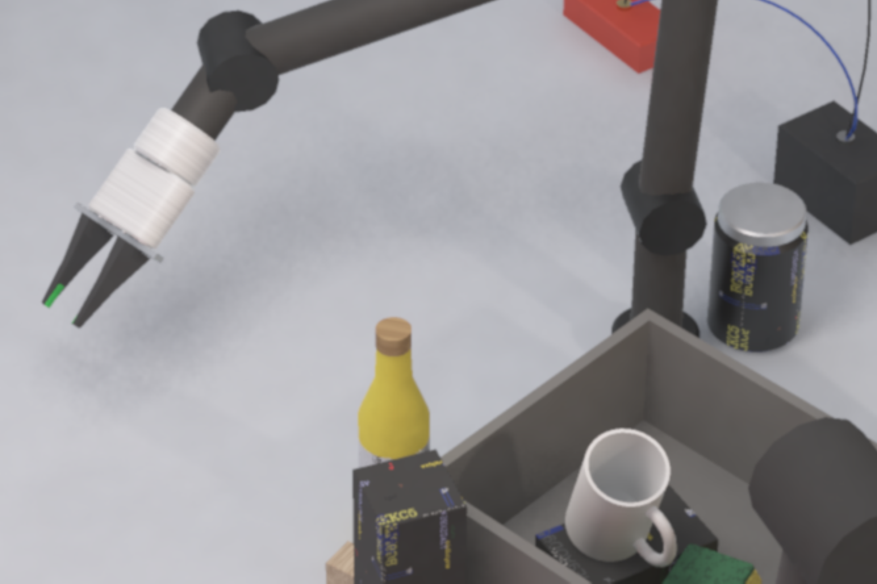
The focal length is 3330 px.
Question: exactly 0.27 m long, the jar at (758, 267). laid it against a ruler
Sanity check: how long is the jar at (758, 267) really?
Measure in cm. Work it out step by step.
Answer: Physical size = 27.0 cm (given)
There's nothing to calculate: the length is 27.0 cm.
